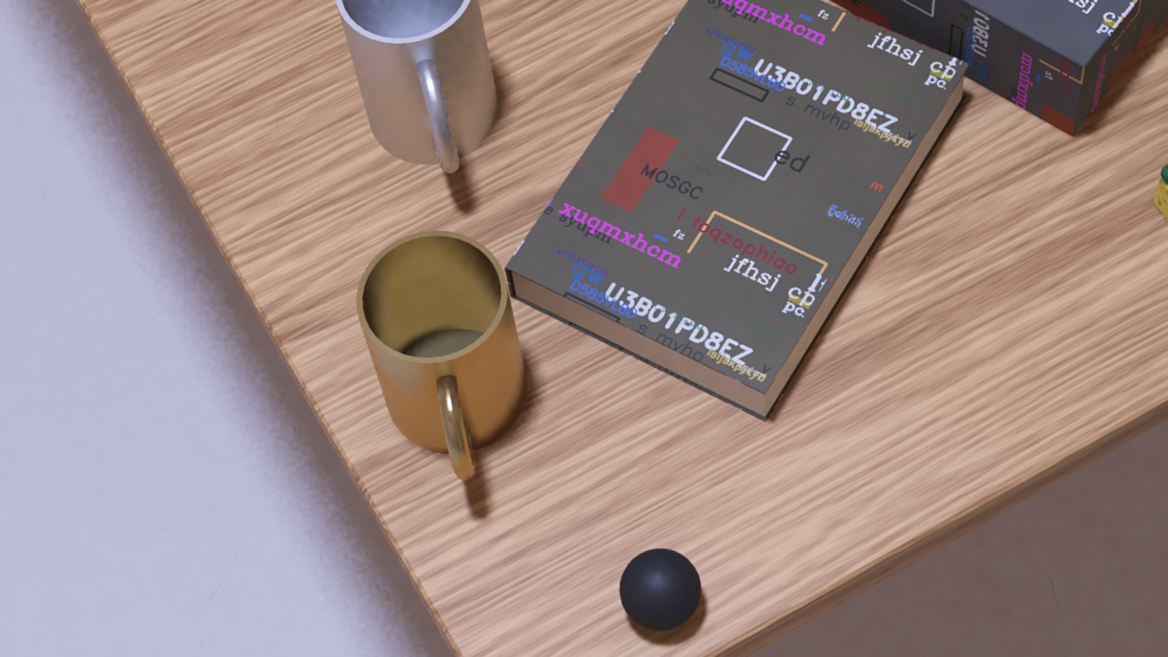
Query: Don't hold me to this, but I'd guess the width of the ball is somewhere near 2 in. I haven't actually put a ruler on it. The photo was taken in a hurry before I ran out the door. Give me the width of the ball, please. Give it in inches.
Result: 1.5
